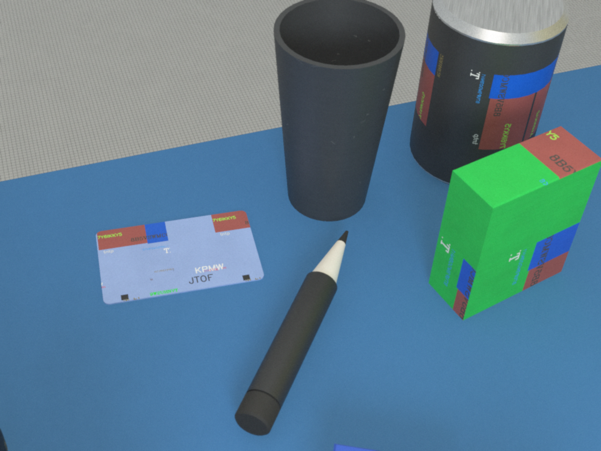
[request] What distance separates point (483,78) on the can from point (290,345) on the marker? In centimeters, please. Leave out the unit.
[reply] 17.7
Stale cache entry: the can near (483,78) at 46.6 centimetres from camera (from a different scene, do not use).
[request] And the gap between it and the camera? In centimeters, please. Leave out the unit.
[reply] 46.2
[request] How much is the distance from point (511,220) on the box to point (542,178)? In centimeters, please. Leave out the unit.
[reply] 2.4
